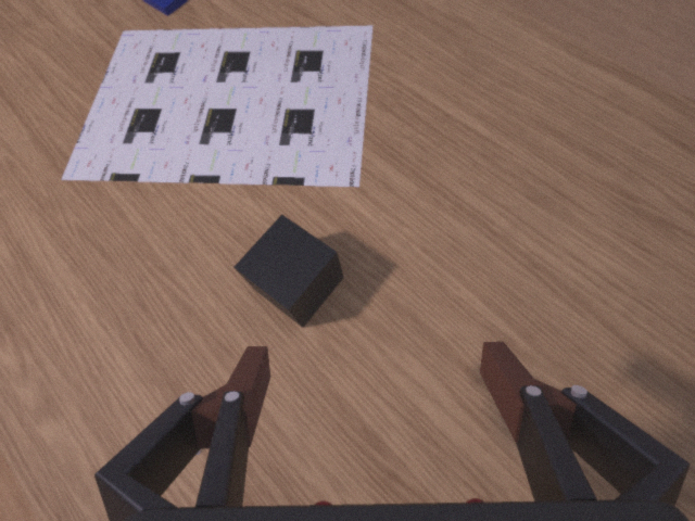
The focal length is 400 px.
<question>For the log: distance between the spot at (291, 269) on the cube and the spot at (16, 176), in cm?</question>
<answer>roughly 33.2 cm</answer>
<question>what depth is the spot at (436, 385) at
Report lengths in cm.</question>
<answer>roughly 29.4 cm</answer>
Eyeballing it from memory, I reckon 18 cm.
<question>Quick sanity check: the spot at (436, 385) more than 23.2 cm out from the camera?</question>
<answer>yes</answer>
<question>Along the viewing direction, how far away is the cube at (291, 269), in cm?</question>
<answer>roughly 28.1 cm</answer>
